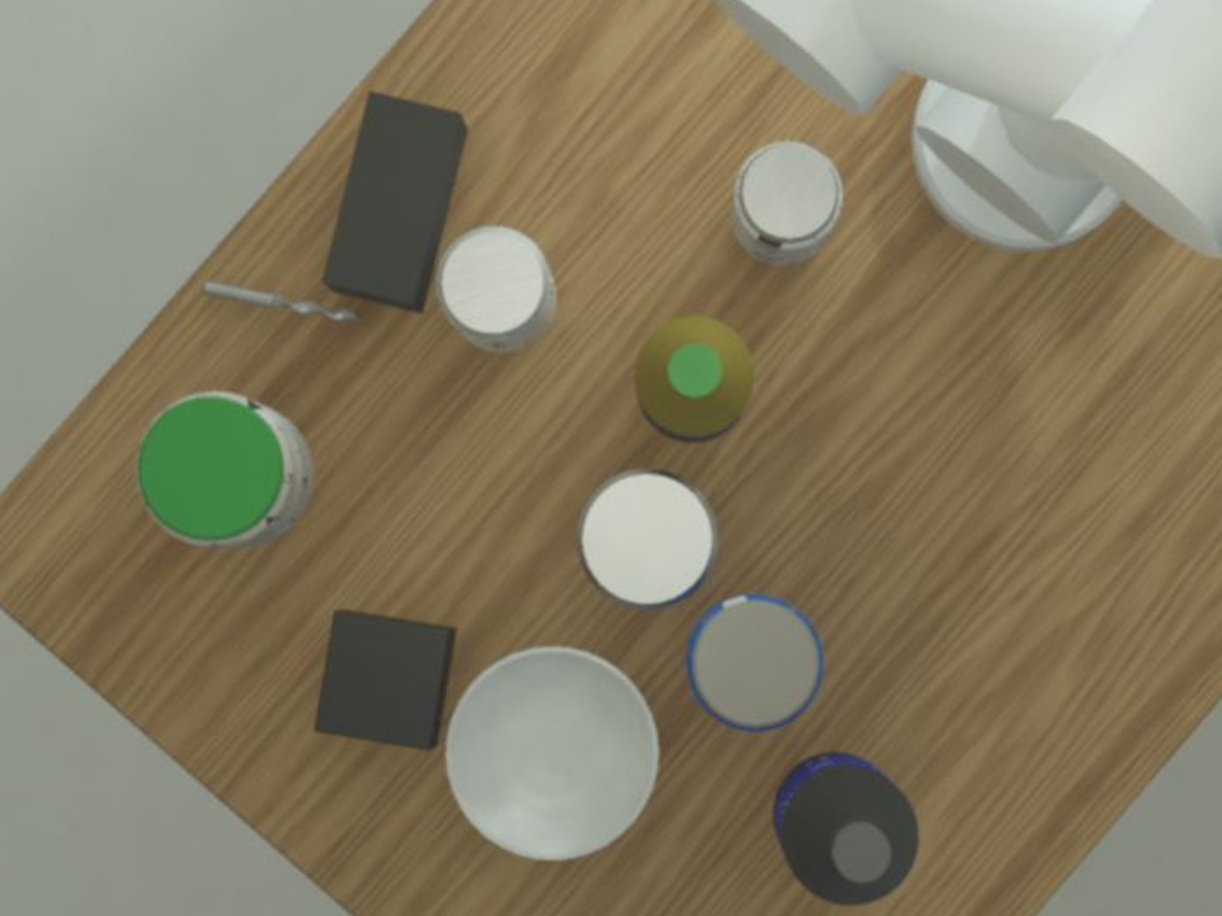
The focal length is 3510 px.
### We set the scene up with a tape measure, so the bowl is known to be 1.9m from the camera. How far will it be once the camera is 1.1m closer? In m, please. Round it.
0.8

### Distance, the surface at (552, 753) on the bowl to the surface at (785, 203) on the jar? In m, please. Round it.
0.3

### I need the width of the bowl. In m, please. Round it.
0.1

